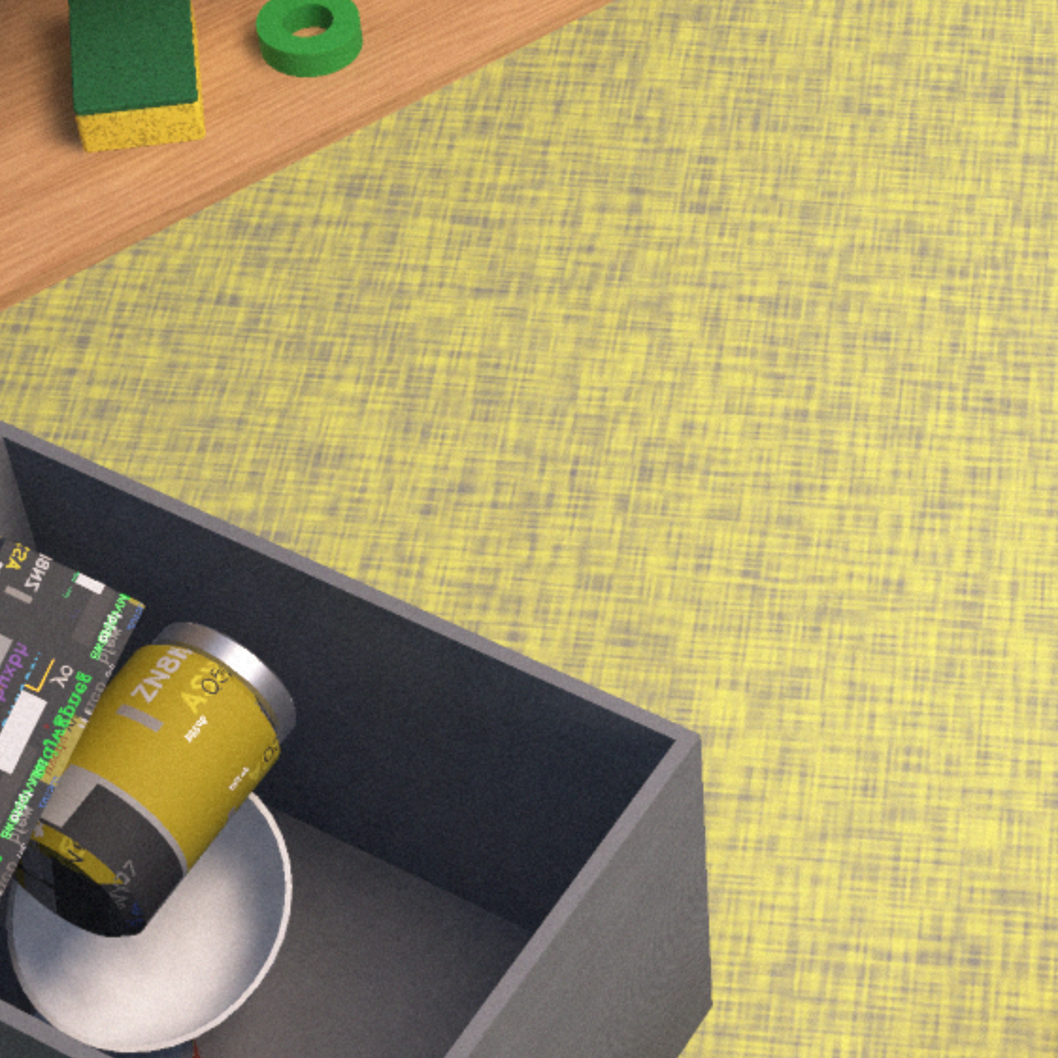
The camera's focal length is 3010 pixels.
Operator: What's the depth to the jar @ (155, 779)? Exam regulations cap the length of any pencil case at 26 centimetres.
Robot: 132 centimetres
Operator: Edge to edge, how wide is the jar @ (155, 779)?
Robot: 7 centimetres
